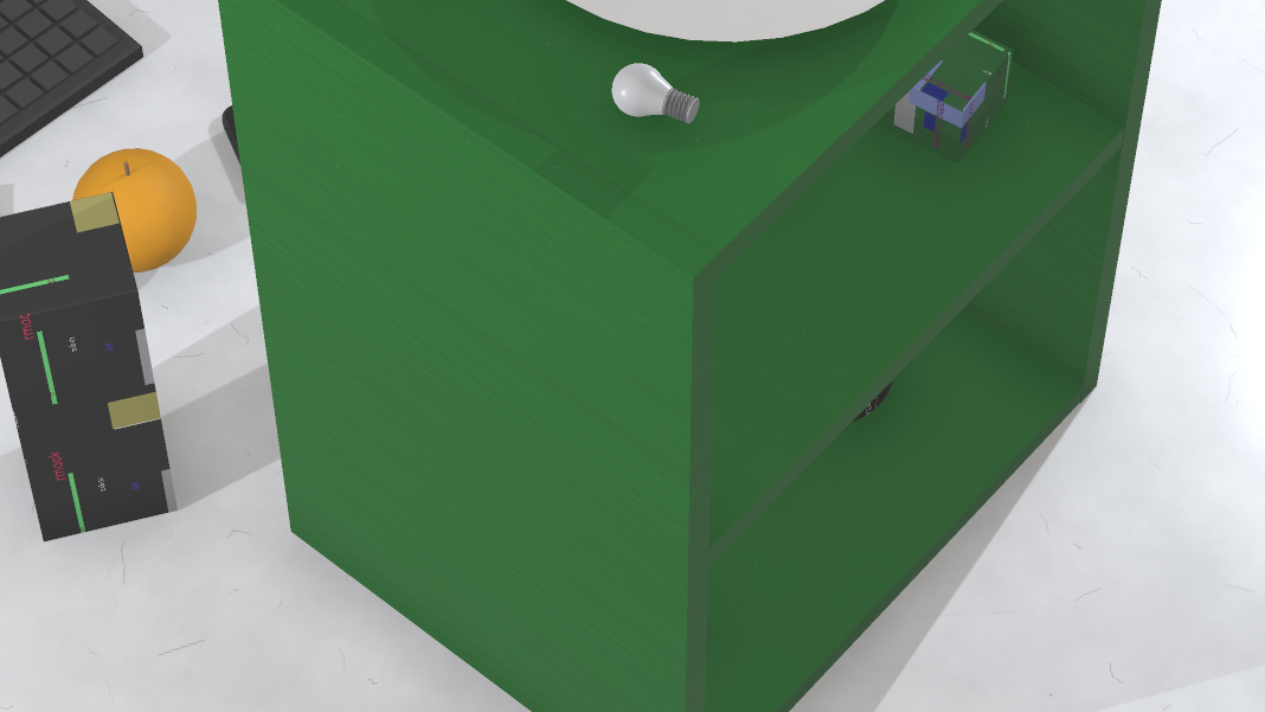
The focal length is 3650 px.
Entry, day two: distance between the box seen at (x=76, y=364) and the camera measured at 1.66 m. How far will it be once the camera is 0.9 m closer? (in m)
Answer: 0.76 m
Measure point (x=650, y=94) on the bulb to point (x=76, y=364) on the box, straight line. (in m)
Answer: around 0.4 m
